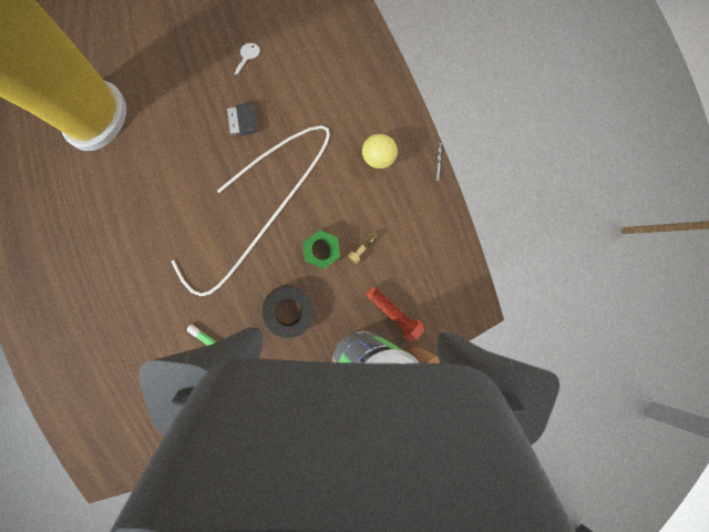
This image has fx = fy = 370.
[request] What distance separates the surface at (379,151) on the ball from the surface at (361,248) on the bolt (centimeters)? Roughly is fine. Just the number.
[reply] 12
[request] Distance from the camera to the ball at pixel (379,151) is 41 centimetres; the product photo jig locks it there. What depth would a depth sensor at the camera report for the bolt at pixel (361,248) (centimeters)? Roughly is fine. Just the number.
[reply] 44
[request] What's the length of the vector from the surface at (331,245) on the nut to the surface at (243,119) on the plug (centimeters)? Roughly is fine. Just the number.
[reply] 19
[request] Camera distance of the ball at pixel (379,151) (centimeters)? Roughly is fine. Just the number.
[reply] 41
